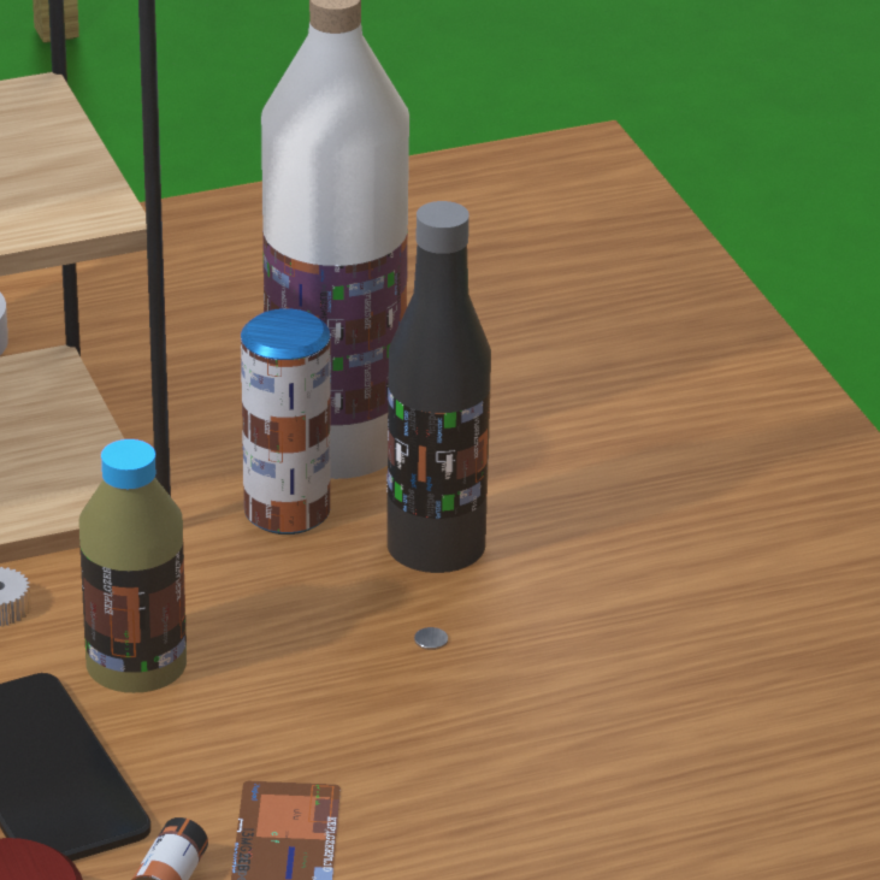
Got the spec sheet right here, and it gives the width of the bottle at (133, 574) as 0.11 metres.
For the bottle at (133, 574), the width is 0.11 metres.
